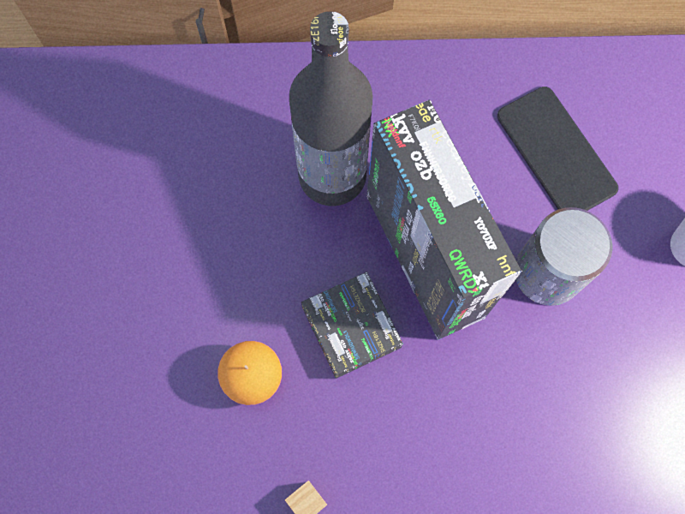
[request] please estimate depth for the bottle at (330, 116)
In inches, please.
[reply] about 29.1 inches
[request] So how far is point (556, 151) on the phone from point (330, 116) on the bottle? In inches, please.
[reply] about 12.7 inches
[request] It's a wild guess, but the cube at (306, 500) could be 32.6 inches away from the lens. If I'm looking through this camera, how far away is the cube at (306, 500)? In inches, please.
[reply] about 32.3 inches
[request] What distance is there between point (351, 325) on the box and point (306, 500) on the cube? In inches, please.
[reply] about 7 inches
